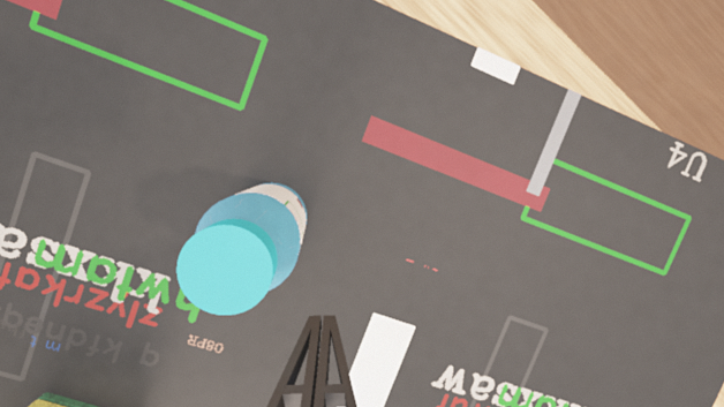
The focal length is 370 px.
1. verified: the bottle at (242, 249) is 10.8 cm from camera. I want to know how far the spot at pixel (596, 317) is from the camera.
24.3 cm.
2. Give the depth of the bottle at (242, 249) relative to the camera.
10.8 cm.
